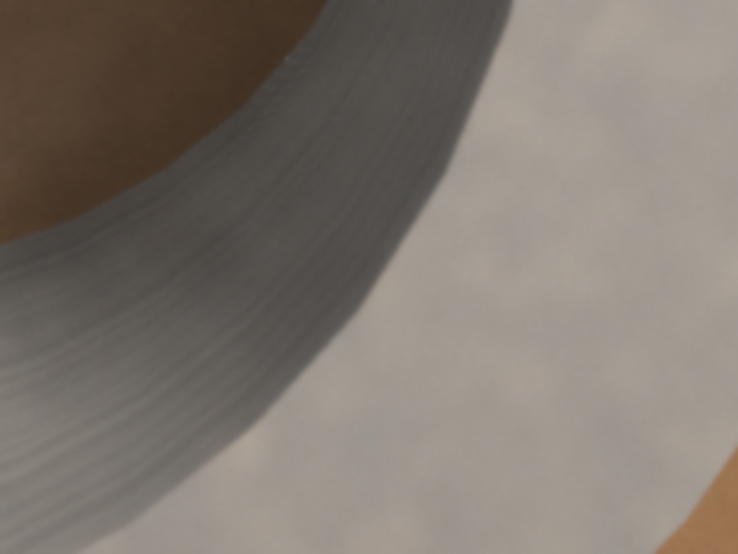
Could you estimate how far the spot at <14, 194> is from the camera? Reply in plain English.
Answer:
I'd estimate 123 mm.
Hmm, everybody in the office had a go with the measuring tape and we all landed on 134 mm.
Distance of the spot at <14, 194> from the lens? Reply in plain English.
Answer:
According to the information above, 134 mm.
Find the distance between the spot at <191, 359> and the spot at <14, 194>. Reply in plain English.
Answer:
I get 41 mm.
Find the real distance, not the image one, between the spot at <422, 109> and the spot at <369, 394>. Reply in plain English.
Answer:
I get 15 mm.
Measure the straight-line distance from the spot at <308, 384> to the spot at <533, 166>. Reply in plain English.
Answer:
14 mm
